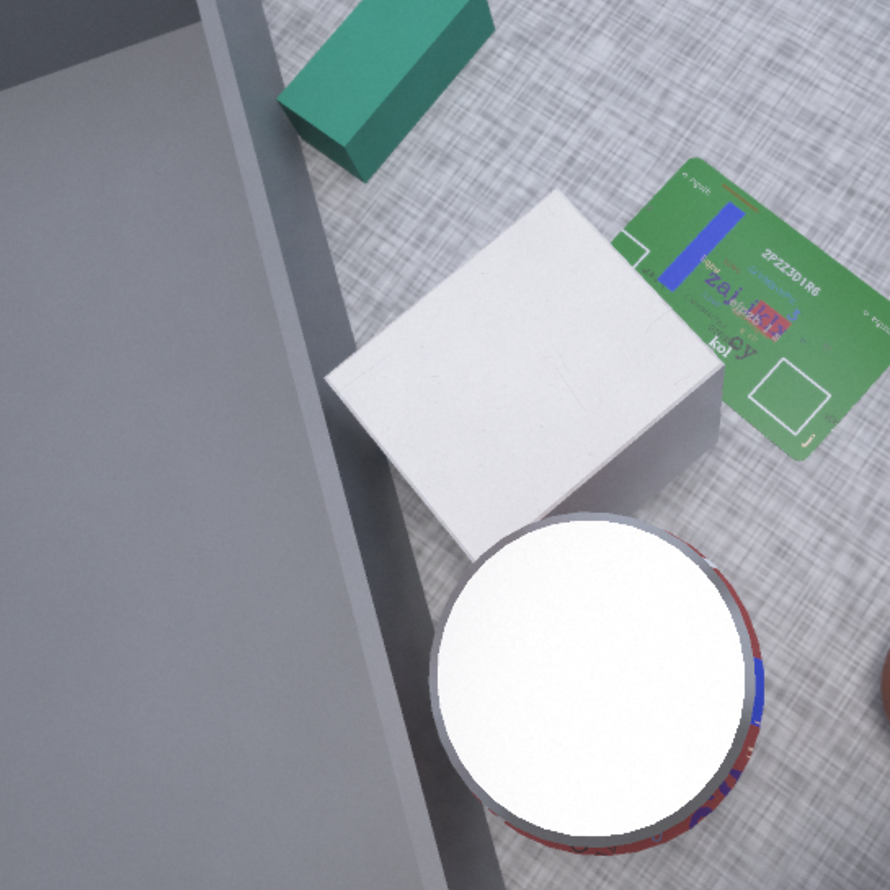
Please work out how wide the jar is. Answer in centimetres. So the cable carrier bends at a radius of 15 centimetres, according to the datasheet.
6.1 centimetres
